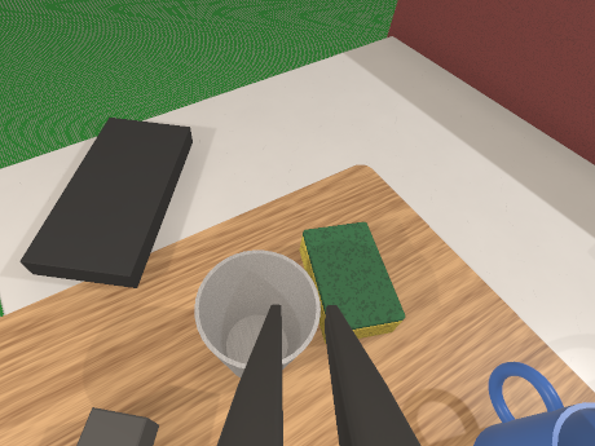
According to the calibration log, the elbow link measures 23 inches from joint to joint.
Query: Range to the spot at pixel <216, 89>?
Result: Around 75.6 inches
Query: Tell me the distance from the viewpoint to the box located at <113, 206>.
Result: Around 14.8 inches
